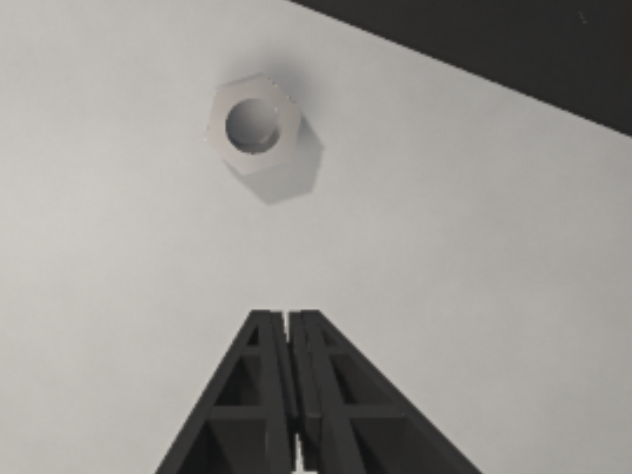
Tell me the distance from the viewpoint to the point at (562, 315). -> approximately 27.3 cm
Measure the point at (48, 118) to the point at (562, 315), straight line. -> approximately 23.2 cm
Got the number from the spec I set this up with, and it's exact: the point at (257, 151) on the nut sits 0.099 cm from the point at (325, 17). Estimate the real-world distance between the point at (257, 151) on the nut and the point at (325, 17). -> That 0.099 cm doesn't fit this picture. I'd estimate 5.6 cm.
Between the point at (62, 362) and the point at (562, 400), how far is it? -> approximately 22.6 cm
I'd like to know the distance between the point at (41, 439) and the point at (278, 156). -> approximately 16.7 cm
